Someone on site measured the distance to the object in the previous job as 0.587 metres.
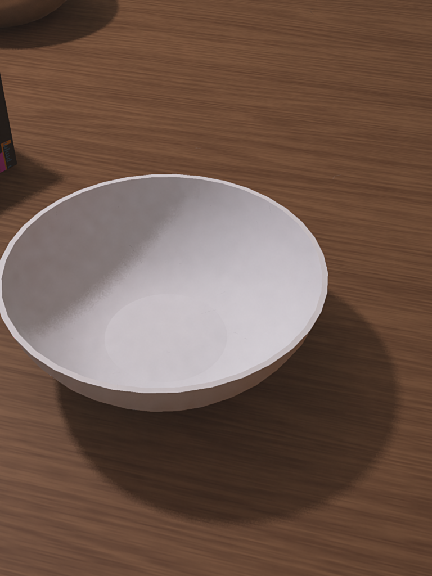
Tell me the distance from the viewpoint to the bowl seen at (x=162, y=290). 0.467 metres
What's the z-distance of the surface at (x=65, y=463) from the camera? 0.379 metres
